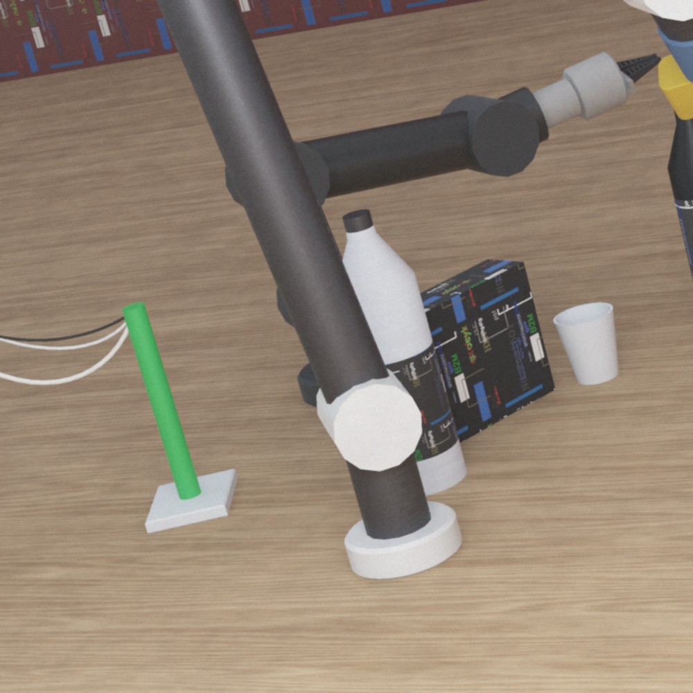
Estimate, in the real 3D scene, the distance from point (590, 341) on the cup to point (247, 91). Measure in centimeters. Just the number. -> 66
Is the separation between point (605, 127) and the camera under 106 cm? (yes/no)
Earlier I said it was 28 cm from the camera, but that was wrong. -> no
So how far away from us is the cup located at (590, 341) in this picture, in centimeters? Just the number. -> 265
